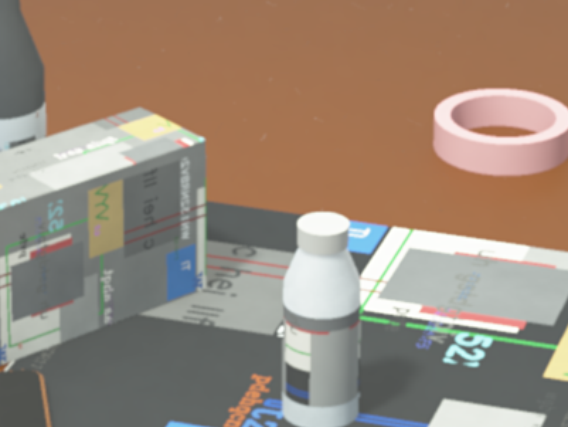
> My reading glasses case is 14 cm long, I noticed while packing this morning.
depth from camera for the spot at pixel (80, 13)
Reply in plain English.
The depth of the spot at pixel (80, 13) is 245 cm.
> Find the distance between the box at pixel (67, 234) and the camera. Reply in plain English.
The range from the camera to the box at pixel (67, 234) is 191 cm.
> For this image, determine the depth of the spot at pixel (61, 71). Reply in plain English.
The distance between the lens and the spot at pixel (61, 71) is 234 cm.
